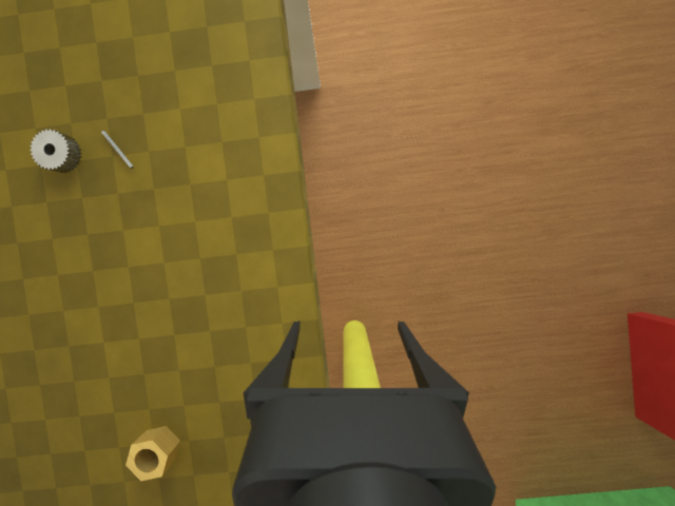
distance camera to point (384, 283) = 1021 mm.
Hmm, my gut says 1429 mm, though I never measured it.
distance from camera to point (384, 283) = 1021 mm.
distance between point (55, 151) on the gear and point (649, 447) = 1887 mm.
